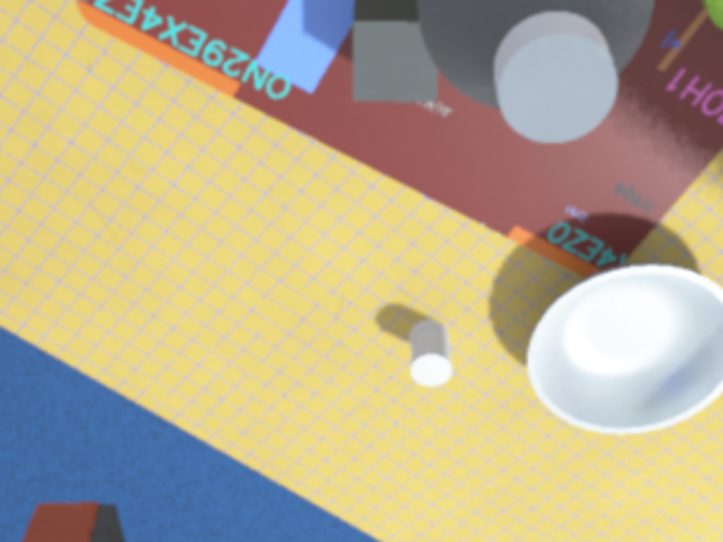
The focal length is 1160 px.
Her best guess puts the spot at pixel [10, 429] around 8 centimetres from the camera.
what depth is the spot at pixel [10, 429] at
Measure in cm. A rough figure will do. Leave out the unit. 170
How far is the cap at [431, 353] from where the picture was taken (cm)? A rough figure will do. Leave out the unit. 54
